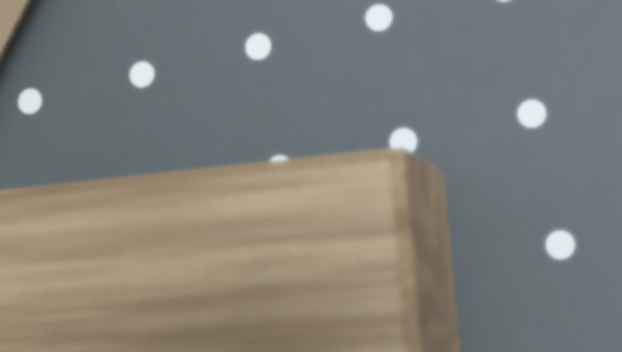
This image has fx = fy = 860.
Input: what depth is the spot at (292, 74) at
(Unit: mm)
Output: 128 mm
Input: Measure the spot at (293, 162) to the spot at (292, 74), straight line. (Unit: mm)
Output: 40 mm
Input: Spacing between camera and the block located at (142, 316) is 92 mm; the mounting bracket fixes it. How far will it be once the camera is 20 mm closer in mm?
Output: 72 mm
